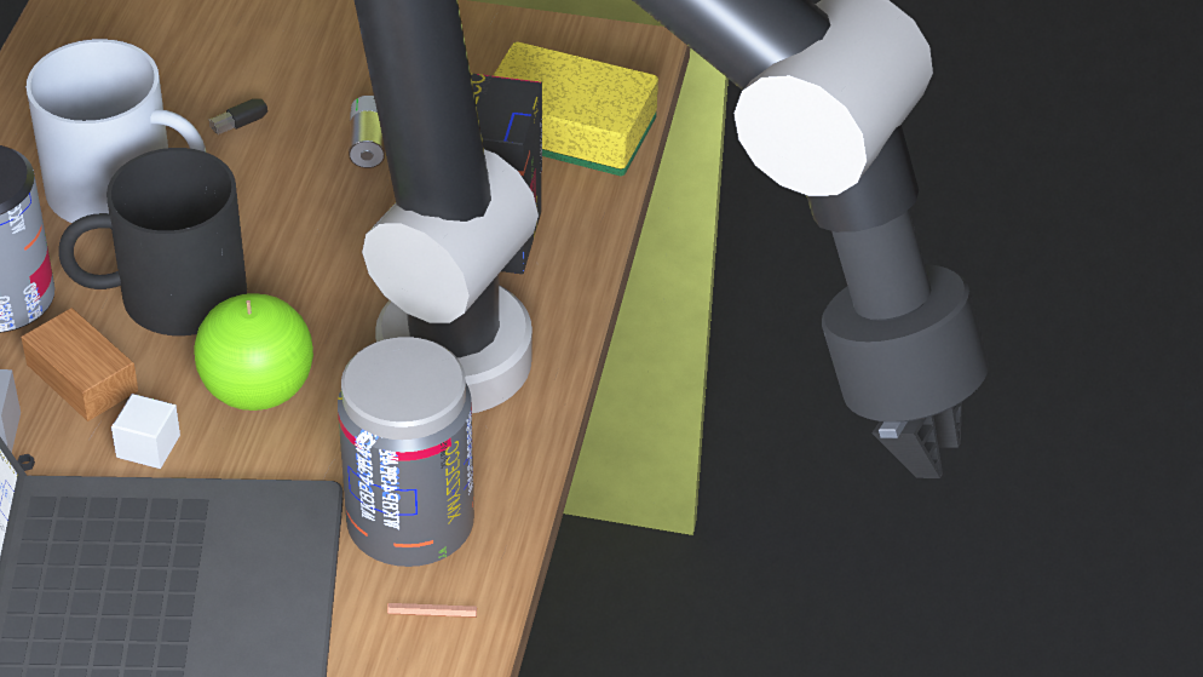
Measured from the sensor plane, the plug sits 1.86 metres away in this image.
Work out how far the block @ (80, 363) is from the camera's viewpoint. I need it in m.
~1.67 metres.
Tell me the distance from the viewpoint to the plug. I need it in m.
1.86 metres.
